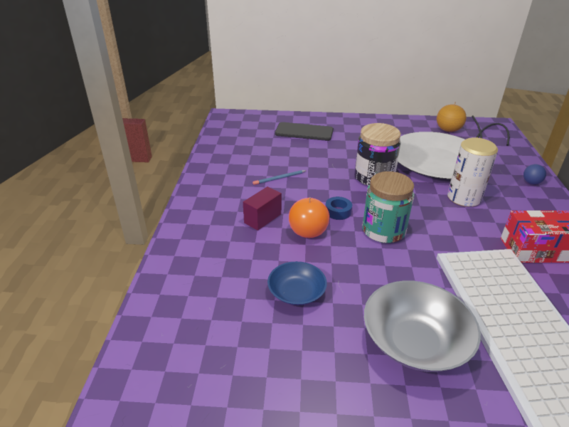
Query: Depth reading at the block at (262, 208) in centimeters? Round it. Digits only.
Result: 82
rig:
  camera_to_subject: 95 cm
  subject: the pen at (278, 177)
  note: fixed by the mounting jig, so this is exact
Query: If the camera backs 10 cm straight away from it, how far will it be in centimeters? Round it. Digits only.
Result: 105
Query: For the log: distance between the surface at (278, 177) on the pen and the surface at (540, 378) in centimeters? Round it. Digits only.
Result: 58
